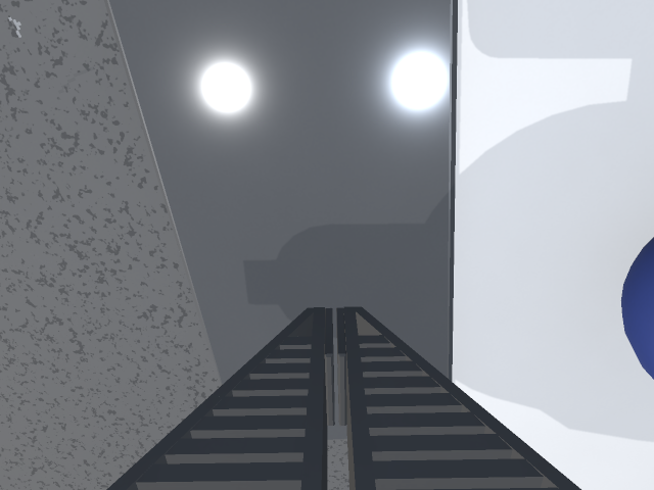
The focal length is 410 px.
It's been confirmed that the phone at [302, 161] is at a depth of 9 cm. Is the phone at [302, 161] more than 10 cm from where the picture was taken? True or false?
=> false
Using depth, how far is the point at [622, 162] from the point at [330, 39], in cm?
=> 7 cm
